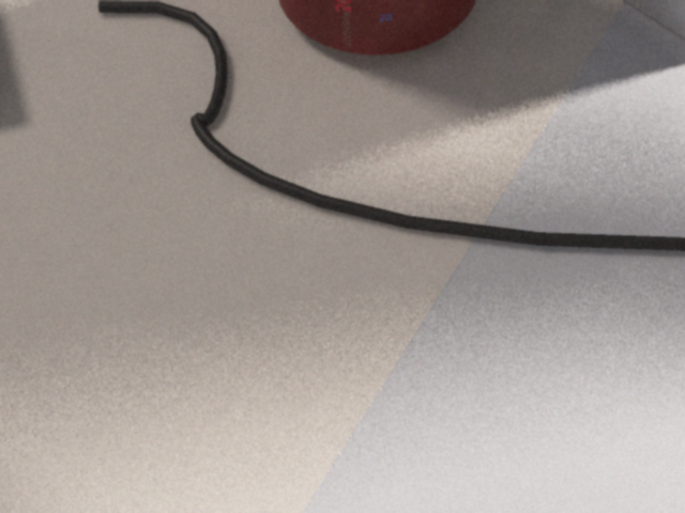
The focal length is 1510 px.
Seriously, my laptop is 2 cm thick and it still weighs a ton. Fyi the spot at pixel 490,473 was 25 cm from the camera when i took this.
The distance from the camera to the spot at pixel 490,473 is 25 cm.
